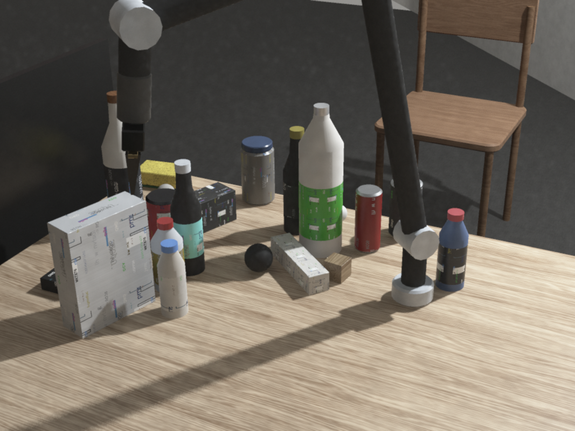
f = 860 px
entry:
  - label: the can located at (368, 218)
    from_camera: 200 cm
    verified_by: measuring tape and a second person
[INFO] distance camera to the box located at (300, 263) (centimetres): 191.8
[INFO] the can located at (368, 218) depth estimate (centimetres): 200
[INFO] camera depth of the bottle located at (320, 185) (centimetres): 194.3
